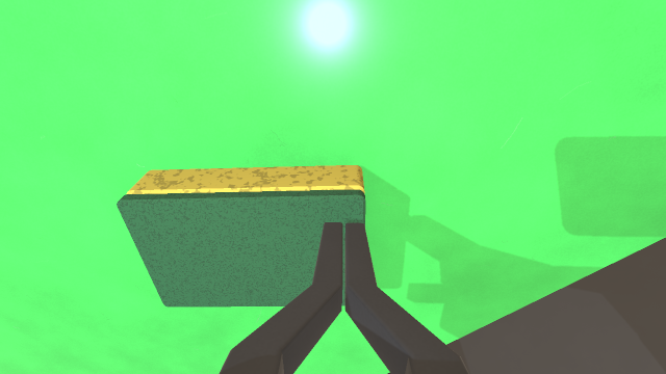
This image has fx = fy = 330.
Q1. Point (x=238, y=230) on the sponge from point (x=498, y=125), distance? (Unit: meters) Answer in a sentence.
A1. Measured in 3D, the distance from point (x=238, y=230) on the sponge to point (x=498, y=125) is 0.116 m.

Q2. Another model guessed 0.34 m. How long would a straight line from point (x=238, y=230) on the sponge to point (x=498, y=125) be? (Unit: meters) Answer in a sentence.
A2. Measured in 3D, the distance from point (x=238, y=230) on the sponge to point (x=498, y=125) is 0.116 m.

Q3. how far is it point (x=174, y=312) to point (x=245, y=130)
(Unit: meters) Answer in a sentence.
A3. A straight line from point (x=174, y=312) to point (x=245, y=130) would be 0.137 m long.

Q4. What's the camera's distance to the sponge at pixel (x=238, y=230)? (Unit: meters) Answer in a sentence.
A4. The camera sees the sponge at pixel (x=238, y=230) at a depth of 0.135 m.

